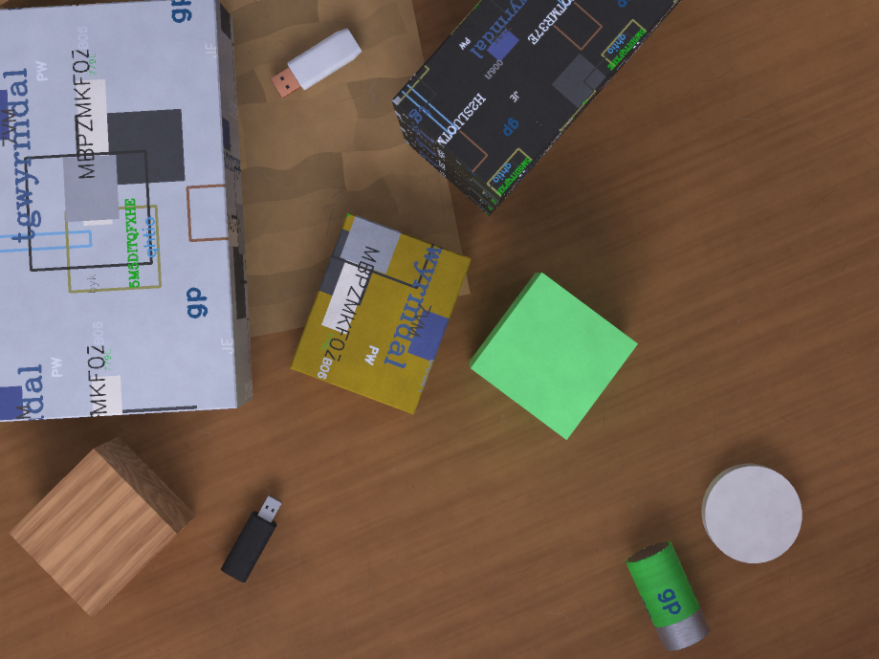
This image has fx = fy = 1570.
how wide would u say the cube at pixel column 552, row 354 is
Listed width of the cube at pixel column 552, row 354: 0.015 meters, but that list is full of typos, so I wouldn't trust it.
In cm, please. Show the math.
Depth ≈ 77.8 cm
Endpoints: (502, 317), (601, 391)
Apparent span = √((601 - 502)² + (391 - 317)²) = 124 px
Real span = depth · apparent span / focal length = 77.8 · 124 / 1570 = 6.1 cm
